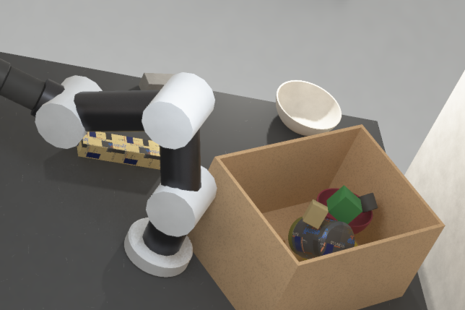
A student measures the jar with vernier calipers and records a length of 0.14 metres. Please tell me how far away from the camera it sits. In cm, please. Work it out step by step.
True size = 14.0 cm (your figure)
Edge pixels: (288, 237), (353, 240)
Size in pixels = sqrt((353 - 288)**2 + (240 - 237)**2) = 65 px
Focal length ~ 1990 px
Distance = focal length * true size / size in pixels = 1990 * 14.0 / 65 = 428.6 cm
